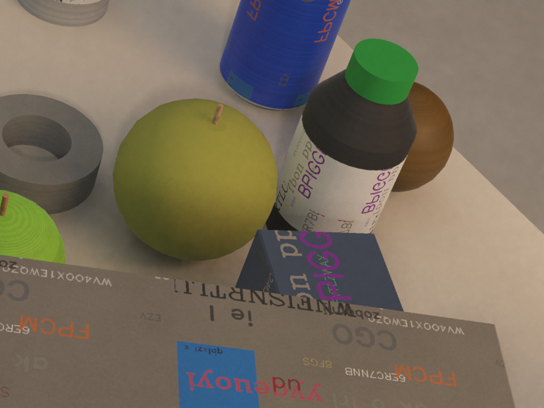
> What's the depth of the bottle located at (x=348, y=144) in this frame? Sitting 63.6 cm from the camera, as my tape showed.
63.6 cm.
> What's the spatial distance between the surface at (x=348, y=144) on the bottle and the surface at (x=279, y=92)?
Approx. 11.8 cm.
